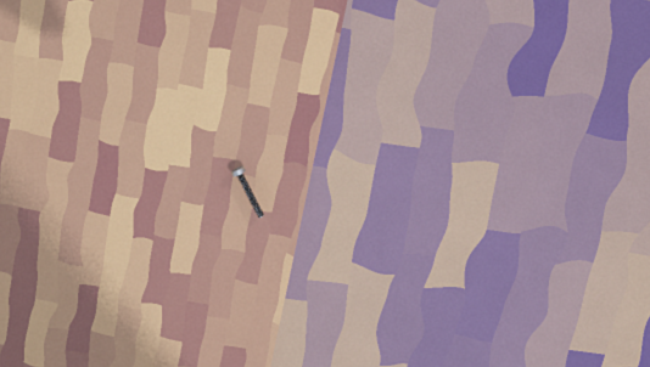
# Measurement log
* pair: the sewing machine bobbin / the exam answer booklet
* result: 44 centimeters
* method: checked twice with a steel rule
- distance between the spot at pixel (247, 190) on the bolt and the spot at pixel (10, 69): 10.3 centimeters.
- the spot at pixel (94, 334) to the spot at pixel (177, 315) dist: 3.6 centimeters.
